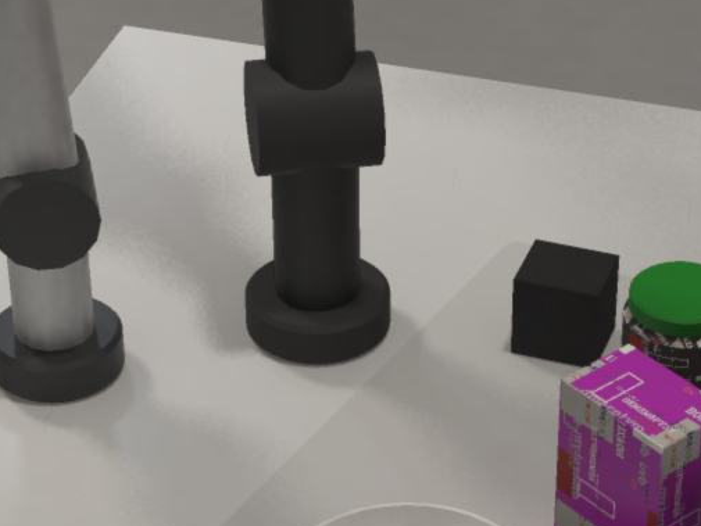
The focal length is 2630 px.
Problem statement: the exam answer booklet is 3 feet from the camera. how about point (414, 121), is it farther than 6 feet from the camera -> yes
